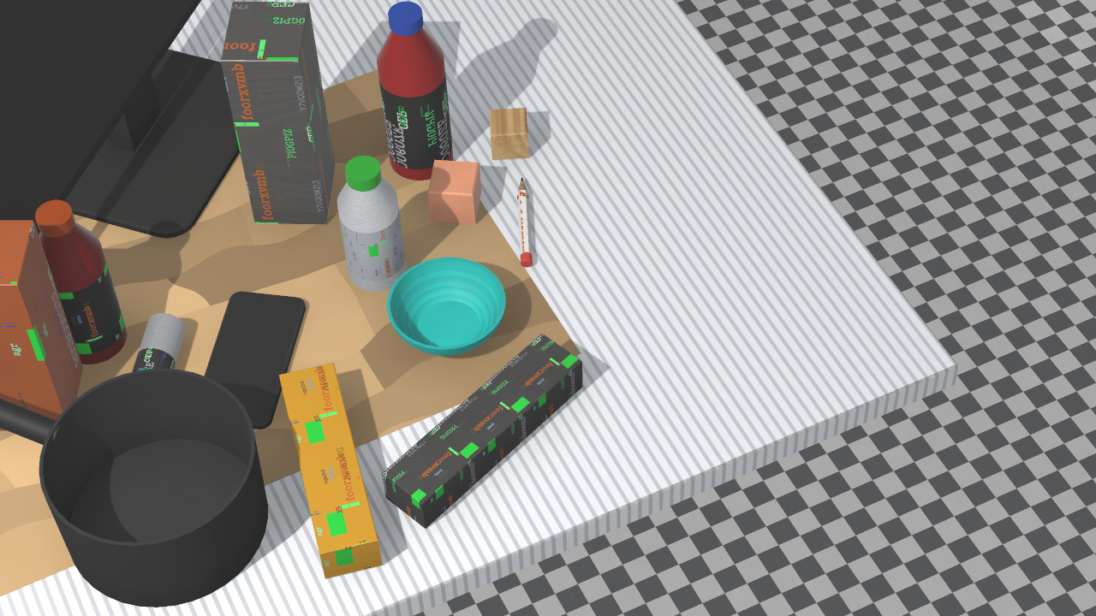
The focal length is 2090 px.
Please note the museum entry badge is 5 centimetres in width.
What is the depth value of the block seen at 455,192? Measured from the camera, the block seen at 455,192 is 188 centimetres away.
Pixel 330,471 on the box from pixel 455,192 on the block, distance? Going straight from pixel 330,471 on the box to pixel 455,192 on the block covers 32 centimetres.
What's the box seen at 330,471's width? Edge to edge, the box seen at 330,471 spans 5 centimetres.
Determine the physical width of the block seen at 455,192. The span of the block seen at 455,192 from edge to edge is 5 centimetres.
